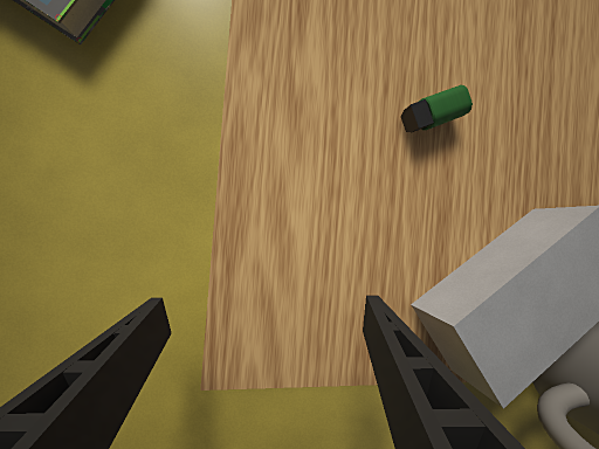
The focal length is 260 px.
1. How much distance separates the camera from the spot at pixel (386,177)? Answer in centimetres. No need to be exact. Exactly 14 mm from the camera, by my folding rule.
14 mm can't be right. It looks like about 14 centimetres.
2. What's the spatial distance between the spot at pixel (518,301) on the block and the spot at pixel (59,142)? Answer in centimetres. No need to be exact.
Close to 21 centimetres.
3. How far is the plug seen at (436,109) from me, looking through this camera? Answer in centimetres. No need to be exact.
The depth is 13 centimetres.
